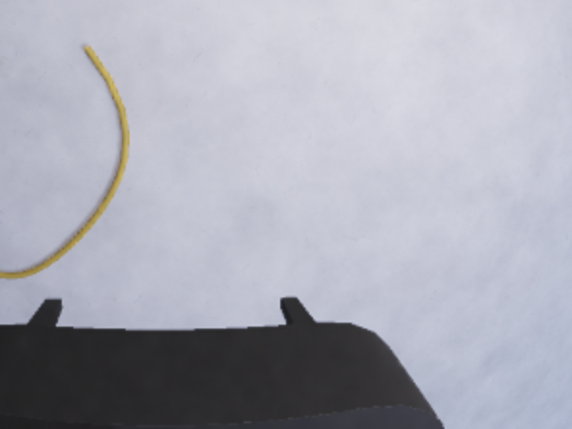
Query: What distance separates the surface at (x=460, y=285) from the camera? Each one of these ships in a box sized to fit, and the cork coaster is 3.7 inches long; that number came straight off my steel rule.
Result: That's 18.6 inches.
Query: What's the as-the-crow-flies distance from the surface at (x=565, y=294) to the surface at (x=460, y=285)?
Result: approx 8.9 inches
